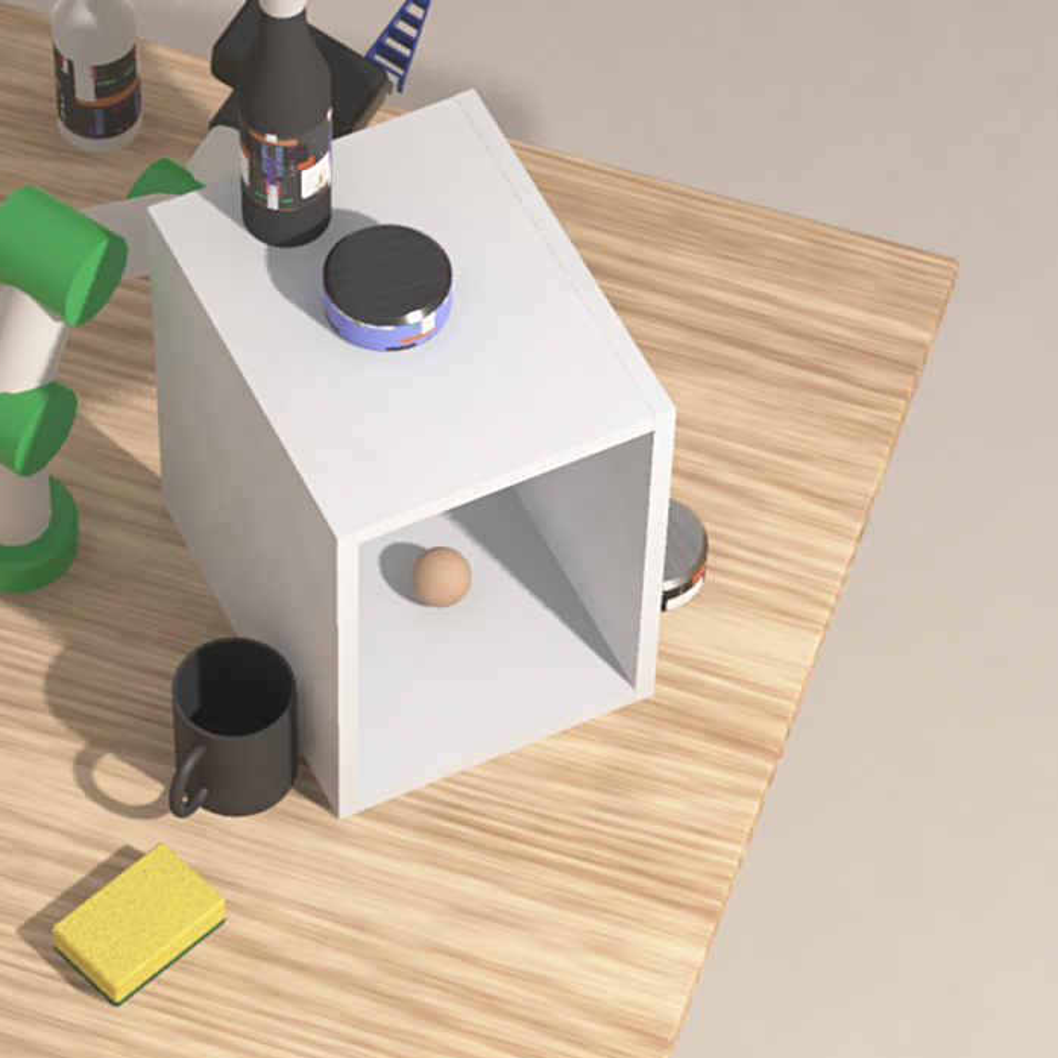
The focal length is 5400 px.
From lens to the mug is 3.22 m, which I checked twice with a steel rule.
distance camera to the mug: 3.22 m
